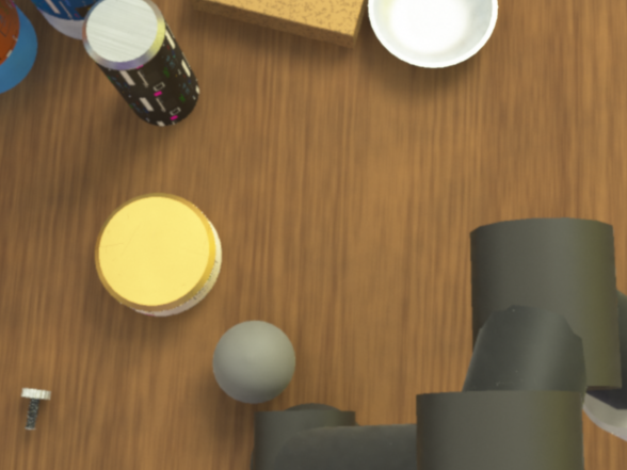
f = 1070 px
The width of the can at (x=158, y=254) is 0.088 m.
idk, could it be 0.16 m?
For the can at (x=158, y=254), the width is 0.088 m.
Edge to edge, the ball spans 0.055 m.
